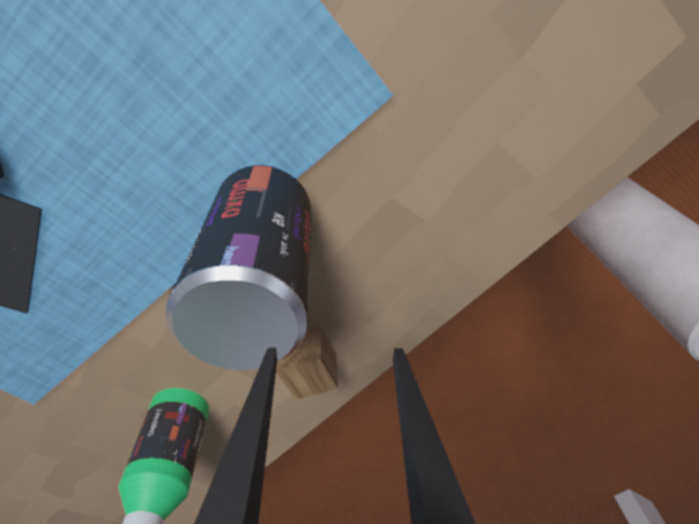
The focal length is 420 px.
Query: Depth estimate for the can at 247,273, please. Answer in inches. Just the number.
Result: 7.1
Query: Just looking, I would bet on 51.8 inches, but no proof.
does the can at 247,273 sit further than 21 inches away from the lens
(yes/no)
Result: no
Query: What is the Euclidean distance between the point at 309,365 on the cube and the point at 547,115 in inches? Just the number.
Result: 9.8
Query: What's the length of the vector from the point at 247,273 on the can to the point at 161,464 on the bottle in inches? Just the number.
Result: 10.1
